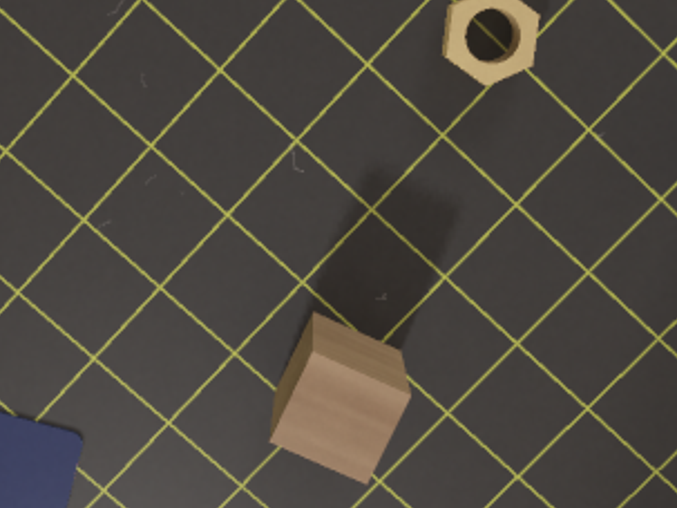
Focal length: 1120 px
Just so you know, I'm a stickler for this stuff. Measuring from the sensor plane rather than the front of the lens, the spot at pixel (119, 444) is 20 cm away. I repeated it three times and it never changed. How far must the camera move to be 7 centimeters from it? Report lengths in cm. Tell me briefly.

That would be 13 centimeters.

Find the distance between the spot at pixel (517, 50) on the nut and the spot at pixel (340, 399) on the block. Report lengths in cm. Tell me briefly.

I get 6.2 centimeters.

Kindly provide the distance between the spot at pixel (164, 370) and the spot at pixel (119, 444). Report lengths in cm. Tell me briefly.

1.6 centimeters

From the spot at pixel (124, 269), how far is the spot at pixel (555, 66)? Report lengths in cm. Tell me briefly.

8.1 centimeters

